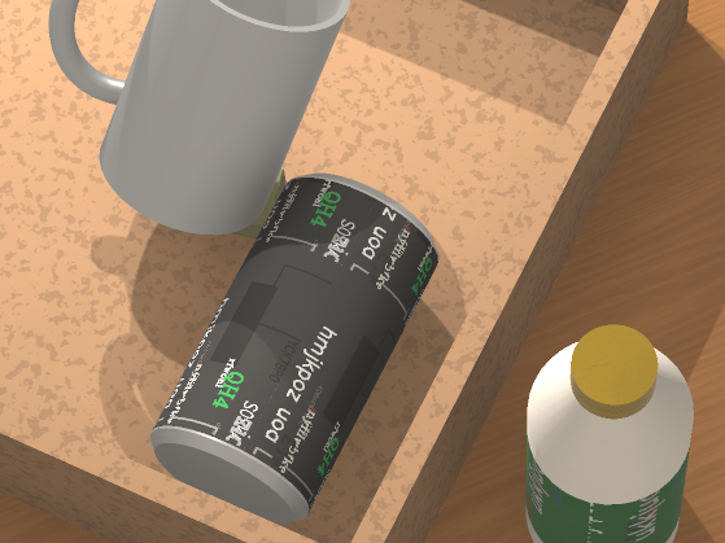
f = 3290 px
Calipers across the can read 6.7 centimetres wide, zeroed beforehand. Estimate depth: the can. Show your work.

Real size = 6.7 cm (given)
Edge pixels: (221, 306), (374, 385)
Size in pixels = √((374 - 221)² + (385 - 306)²) = 172 px
Depth = focal length · real size / size in pixels = 3290 · 6.7 / 172 = 128.2 cm
